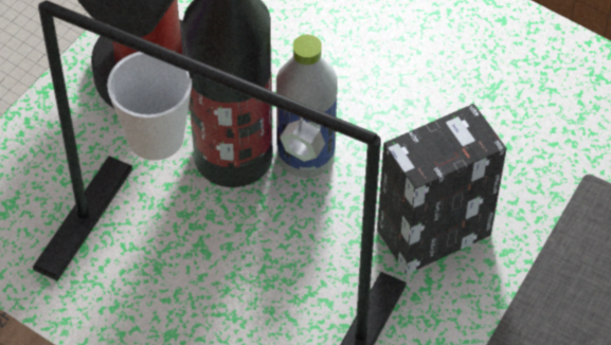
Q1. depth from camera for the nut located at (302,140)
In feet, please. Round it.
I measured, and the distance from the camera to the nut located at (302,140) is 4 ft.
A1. It's 4 ft, as stated.

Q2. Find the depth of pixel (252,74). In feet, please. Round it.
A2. 5 ft.

